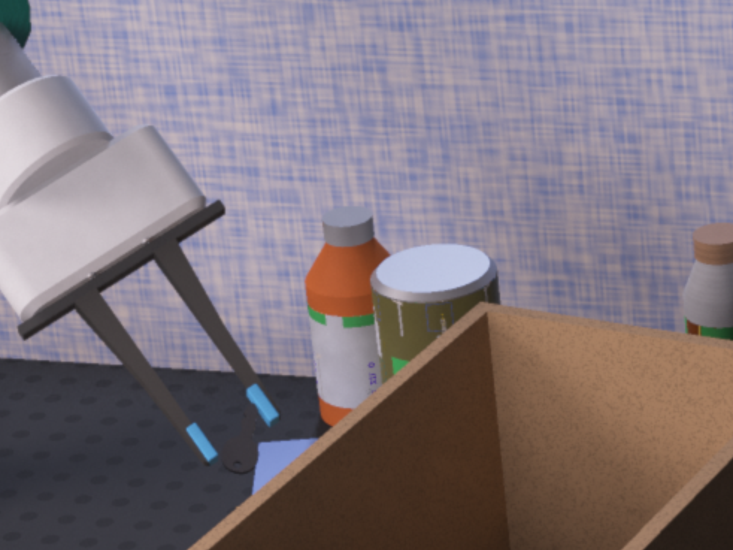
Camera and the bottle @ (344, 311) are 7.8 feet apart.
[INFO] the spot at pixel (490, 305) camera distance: 7 feet
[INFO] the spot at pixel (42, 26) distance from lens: 9.3 feet
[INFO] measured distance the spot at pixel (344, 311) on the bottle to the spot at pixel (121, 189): 1.1 feet
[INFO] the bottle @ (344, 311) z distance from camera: 7.8 feet
